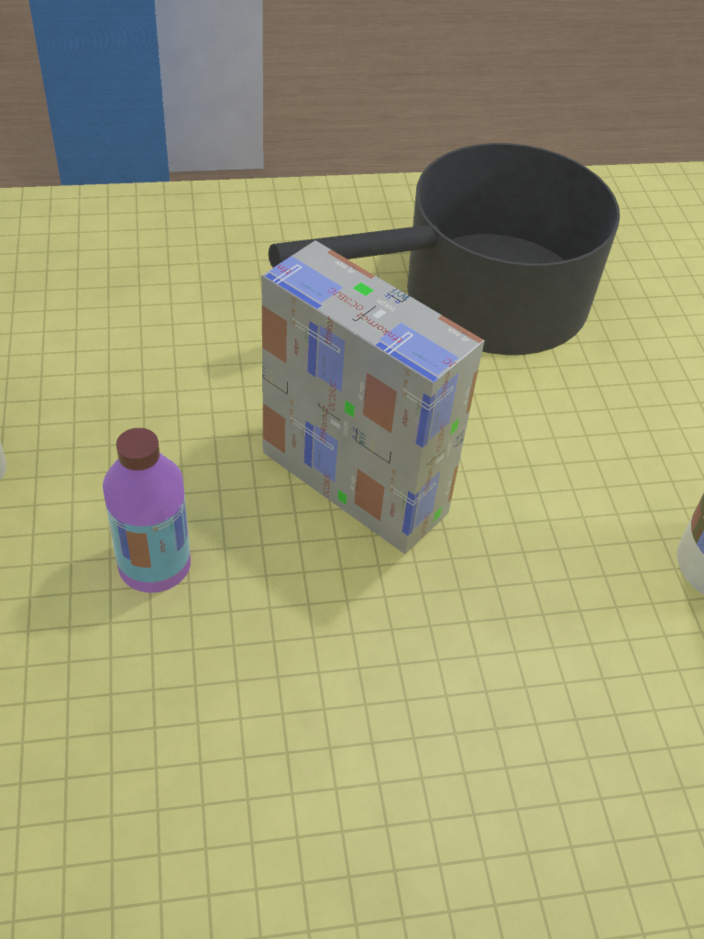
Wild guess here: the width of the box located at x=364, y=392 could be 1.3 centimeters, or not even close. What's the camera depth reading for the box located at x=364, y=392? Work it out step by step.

Real size ~ 18.4 cm
Endpoints: (262, 339), (459, 456)
Apparent size = sqrt((459 - 262)**2 + (456 - 339)**2) = 229 px
Focal length ~ 1060 px
Depth = focal length * real size / apparent size = 1060 * 18.4 / 229 = 85.2 cm
